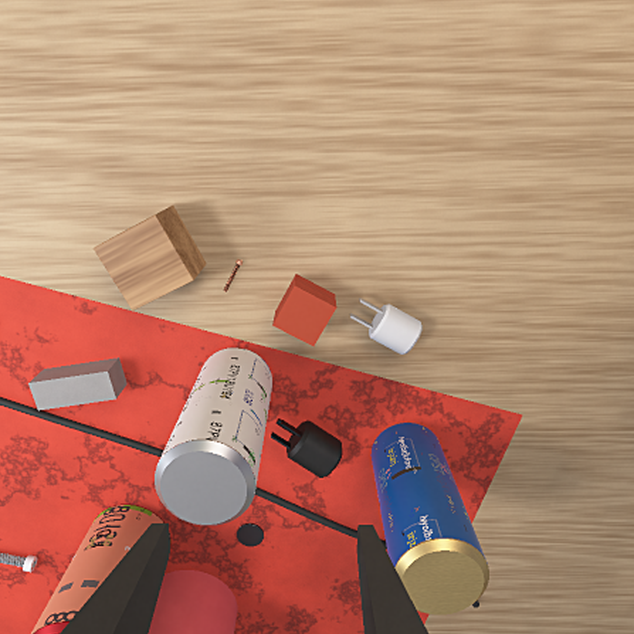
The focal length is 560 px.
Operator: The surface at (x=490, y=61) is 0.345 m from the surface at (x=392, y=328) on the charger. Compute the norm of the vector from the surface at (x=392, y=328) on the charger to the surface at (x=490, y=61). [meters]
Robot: 0.345 m
